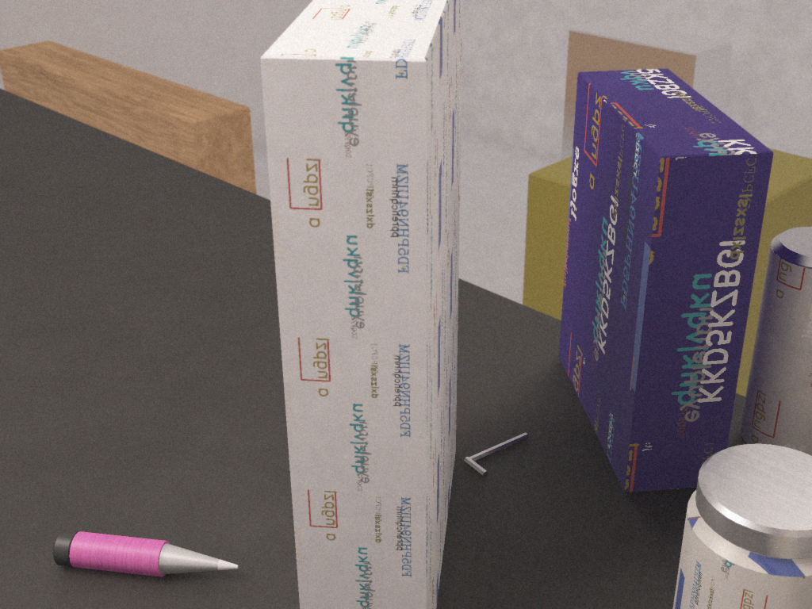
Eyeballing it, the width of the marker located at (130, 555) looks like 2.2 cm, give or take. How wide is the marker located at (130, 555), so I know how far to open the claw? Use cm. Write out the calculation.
Depth ≈ 54.3 cm
Edge pixels: (143, 574), (147, 538)
Size in pixels = √((147 − 143)² + (574 − 538)²) = 36 px
Focal length ≈ 1060 px
Real size = depth × size in pixels / focal length = 54.3 × 36 / 1060 = 1.8 cm
